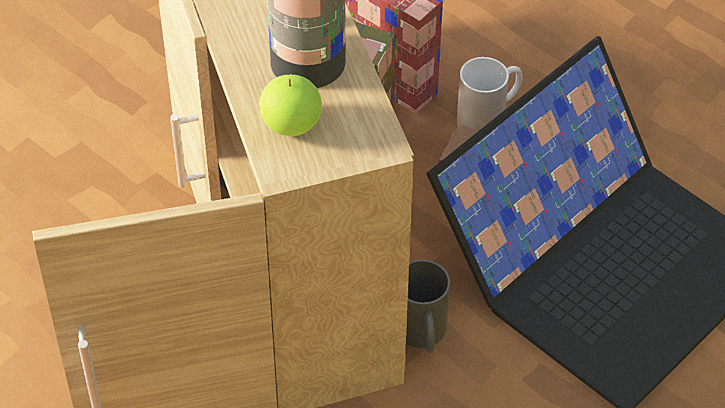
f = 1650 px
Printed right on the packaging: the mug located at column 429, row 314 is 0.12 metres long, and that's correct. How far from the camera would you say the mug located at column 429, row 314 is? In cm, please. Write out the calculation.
Real span = 12.0 cm (given)
Edges: (426, 350), (430, 261)
Span in the image = √((430 − 426)² + (350 − 261)²) = 89 px
Depth = focal length × real span ÷ span in the image = 1650 × 12.0 ÷ 89 = 222.5 cm
